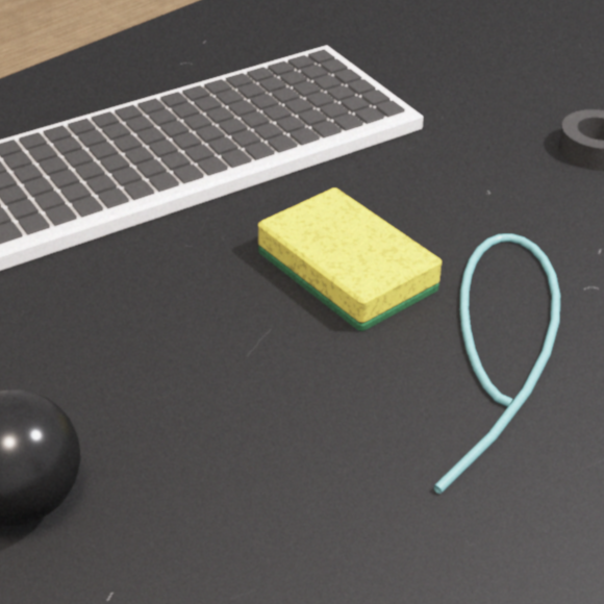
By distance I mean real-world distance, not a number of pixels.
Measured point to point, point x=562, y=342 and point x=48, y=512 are 320 mm apart.
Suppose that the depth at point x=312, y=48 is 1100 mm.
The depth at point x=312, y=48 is 1100 mm.
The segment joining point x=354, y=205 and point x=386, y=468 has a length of 224 mm.
